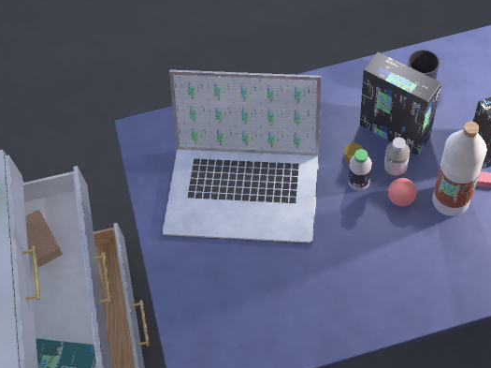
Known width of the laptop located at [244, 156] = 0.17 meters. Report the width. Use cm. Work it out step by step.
Real size = 17.0 cm (your figure)
No estimate is needed, so the answer is 17.0 cm.
